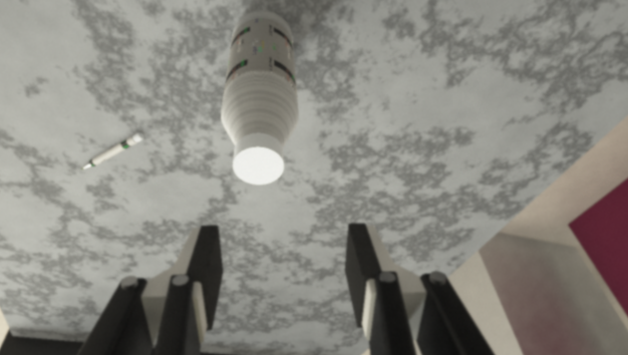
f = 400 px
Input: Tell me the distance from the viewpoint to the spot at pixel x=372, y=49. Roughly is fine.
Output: 36 cm.
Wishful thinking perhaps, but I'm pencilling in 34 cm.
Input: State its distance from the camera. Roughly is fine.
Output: 36 cm.
